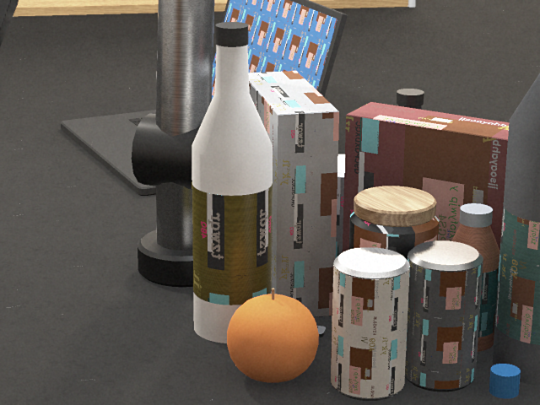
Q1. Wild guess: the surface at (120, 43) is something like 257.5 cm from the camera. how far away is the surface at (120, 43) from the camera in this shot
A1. 251.1 cm

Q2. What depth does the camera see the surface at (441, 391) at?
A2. 119.3 cm

